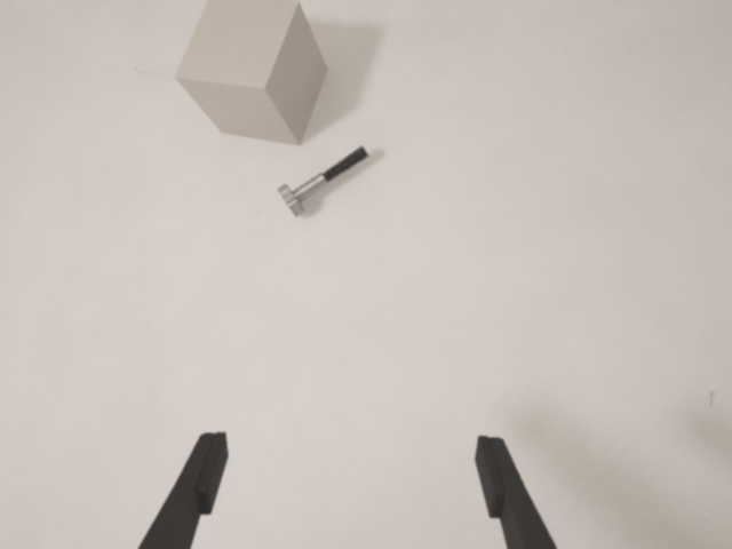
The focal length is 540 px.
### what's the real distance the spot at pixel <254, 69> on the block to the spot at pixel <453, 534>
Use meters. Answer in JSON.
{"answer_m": 0.184}

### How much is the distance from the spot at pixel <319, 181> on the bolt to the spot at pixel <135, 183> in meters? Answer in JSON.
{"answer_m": 0.097}

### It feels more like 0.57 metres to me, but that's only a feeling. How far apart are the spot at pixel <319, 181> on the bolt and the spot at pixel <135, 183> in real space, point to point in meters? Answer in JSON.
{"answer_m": 0.097}

